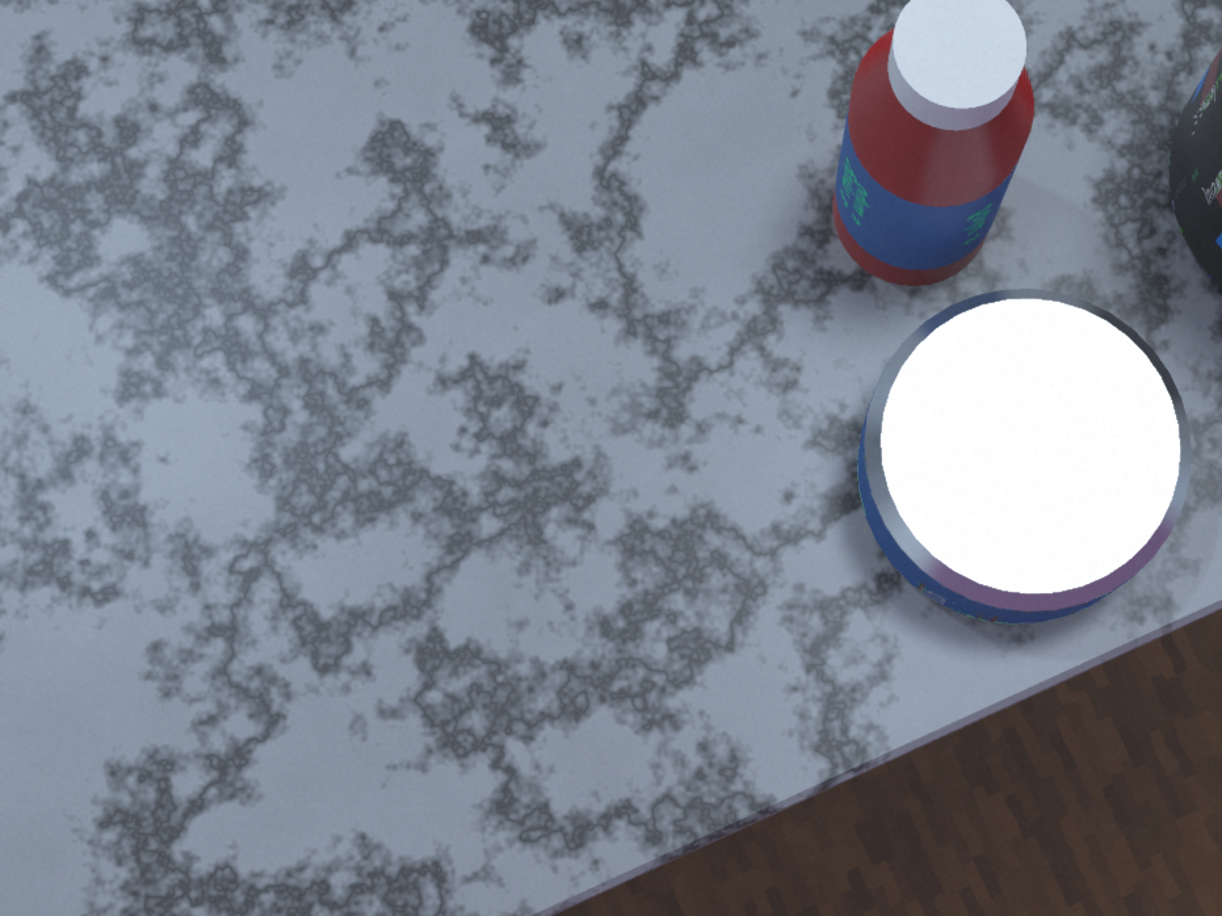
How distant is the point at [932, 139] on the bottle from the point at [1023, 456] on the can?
roughly 8.9 centimeters
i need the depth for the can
roughly 50 centimeters
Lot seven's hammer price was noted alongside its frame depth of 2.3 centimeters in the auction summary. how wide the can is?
roughly 8.7 centimeters
